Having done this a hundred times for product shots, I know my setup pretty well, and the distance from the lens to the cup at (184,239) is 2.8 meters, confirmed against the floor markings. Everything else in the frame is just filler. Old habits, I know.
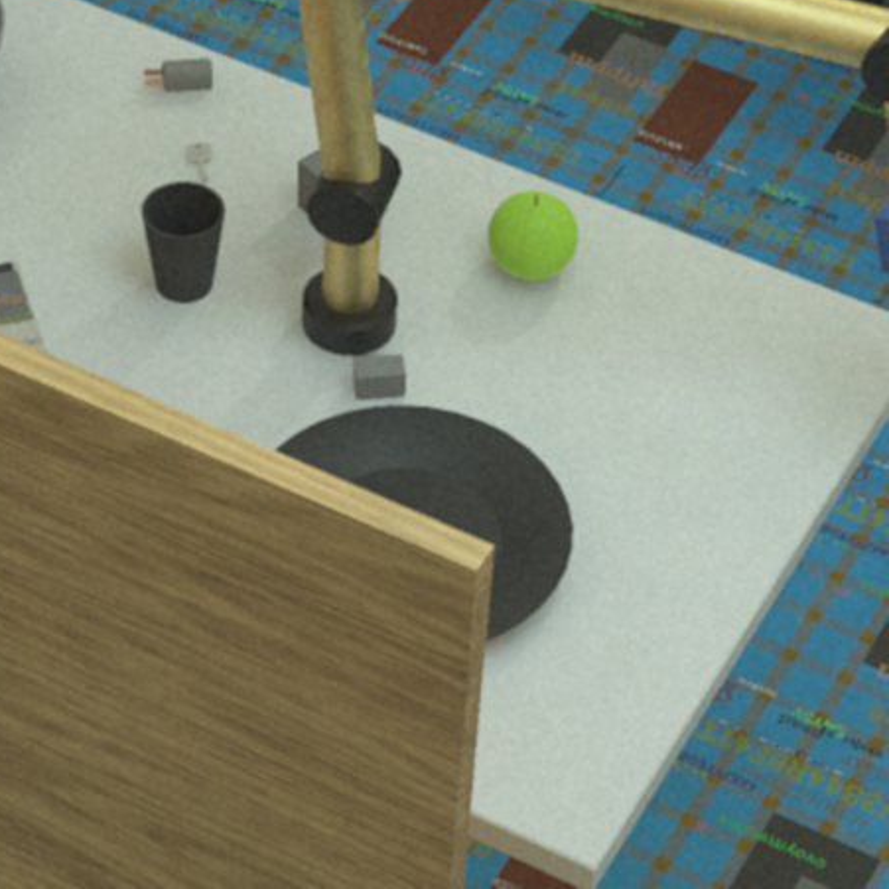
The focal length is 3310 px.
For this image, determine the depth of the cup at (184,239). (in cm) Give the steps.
Depth = 280.0 cm (your figure)
Answer: 280.0 cm
